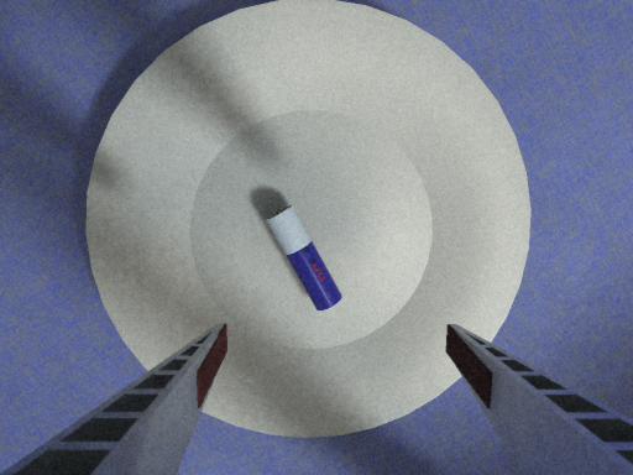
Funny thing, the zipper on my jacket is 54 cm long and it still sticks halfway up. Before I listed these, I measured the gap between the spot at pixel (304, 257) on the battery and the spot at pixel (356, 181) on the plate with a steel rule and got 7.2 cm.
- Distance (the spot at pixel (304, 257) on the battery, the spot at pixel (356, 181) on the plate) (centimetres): 7.2
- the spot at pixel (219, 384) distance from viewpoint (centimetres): 32.7
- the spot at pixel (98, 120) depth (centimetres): 30.2
